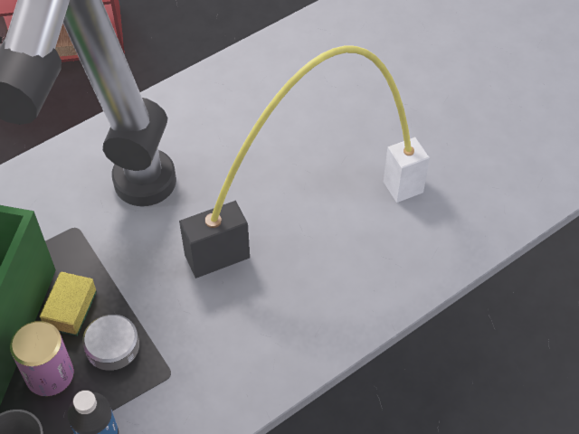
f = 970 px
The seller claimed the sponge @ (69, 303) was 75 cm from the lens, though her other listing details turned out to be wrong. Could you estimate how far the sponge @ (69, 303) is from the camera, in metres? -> Looks like 1.53 m.
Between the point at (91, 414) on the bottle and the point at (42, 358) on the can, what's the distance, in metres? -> Approximately 0.12 m.
